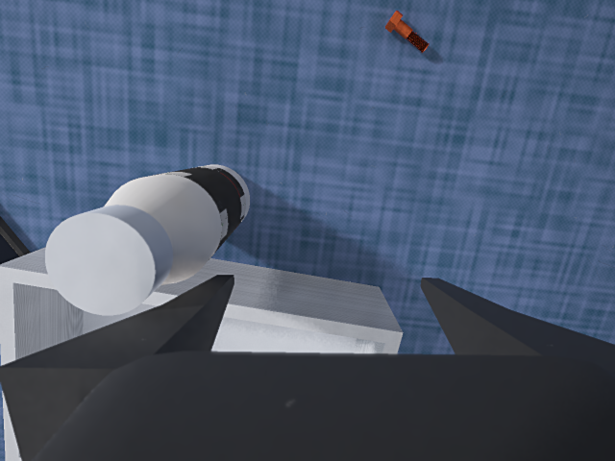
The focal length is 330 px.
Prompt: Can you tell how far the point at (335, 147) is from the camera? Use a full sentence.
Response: Relative to the camera, the point at (335, 147) sits at a depth of 0.204m.

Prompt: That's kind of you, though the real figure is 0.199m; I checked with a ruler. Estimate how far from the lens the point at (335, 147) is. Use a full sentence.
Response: The point at (335, 147) sits 0.199m from the camera.

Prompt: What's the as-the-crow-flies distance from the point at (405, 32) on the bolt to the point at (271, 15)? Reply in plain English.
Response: Straight-line distance, the point at (405, 32) on the bolt to the point at (271, 15): 0.073m.

